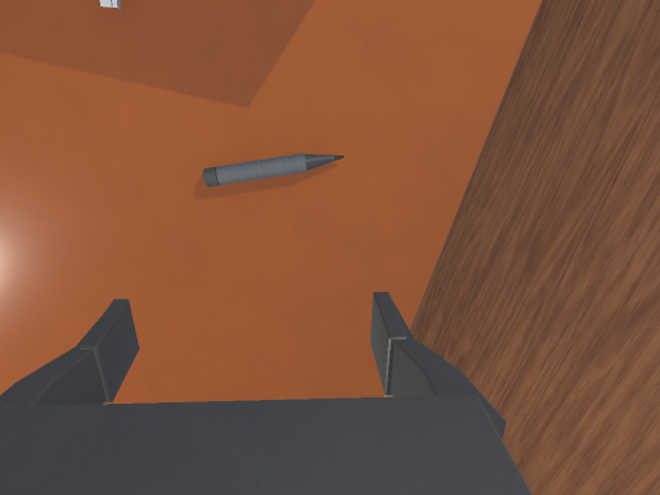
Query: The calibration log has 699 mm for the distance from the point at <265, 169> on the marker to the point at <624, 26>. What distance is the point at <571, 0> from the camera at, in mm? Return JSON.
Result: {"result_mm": 820}
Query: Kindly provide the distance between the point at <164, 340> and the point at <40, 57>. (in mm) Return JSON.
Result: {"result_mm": 265}
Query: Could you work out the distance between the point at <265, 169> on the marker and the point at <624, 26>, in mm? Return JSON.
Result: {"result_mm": 699}
